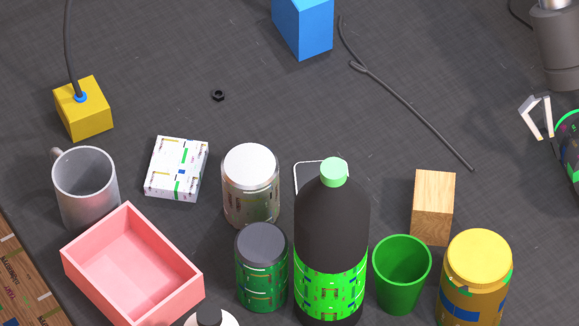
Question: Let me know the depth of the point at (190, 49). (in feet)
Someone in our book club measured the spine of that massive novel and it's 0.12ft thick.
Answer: roughly 6.9ft

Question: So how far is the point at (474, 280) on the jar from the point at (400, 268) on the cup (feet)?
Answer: roughly 0.5ft

